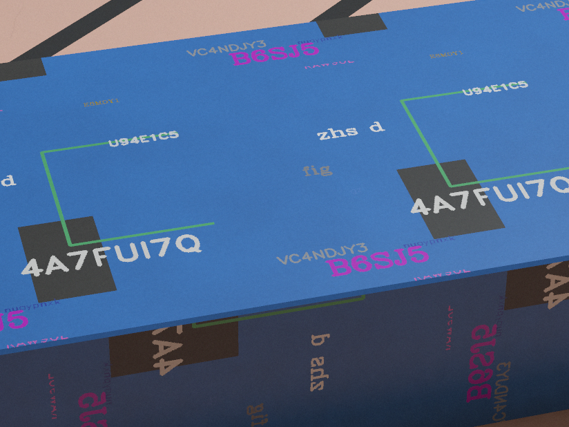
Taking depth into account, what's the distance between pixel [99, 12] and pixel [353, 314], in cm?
20.6
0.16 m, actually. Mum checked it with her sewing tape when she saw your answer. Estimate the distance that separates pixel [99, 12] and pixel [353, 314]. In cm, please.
16
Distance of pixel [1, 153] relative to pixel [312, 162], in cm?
5.5
